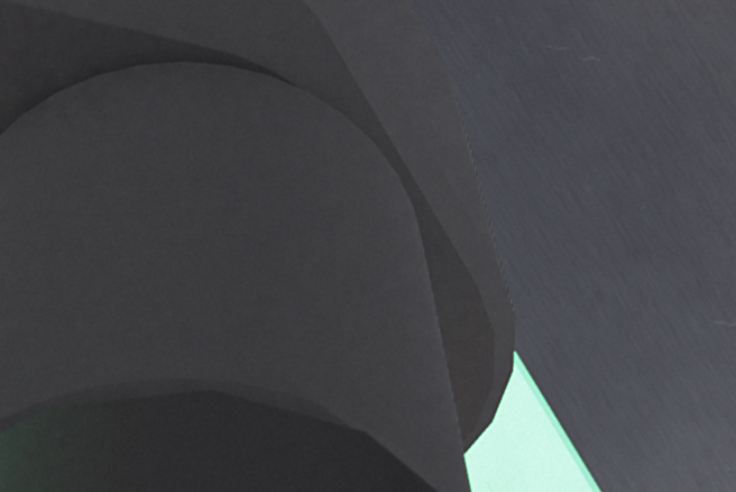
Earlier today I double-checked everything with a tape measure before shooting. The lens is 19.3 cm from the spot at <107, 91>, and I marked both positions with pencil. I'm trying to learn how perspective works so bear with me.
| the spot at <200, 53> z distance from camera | 20 cm |
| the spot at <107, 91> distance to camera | 19.3 cm |
